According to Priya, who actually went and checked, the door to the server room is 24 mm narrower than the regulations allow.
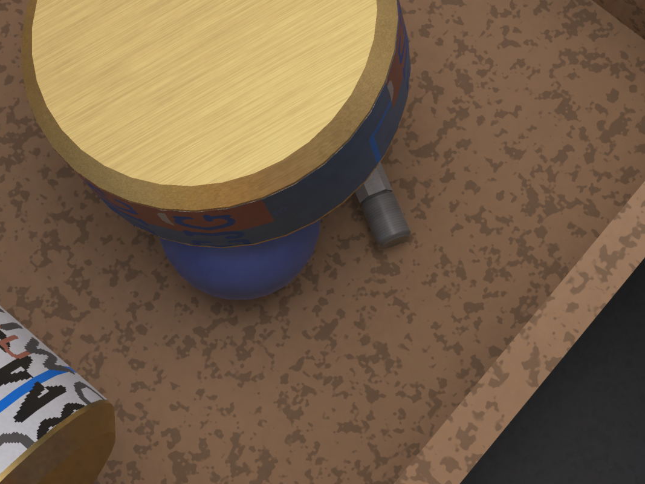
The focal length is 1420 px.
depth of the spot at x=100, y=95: 307 mm
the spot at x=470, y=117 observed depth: 382 mm
